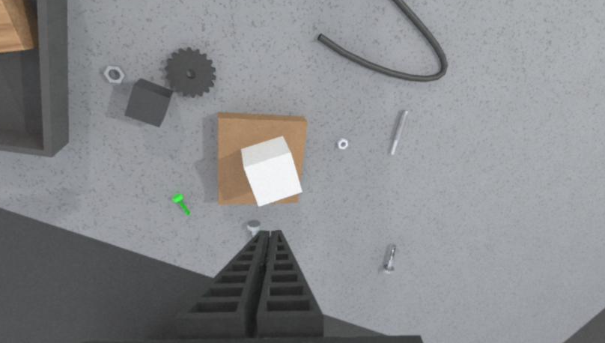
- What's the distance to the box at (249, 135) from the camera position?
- Roughly 290 mm
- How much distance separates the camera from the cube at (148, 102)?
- Roughly 253 mm
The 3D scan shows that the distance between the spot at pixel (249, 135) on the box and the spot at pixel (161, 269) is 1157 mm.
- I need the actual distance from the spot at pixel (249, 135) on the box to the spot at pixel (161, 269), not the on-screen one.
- 1157 mm
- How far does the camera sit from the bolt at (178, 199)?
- Roughly 315 mm
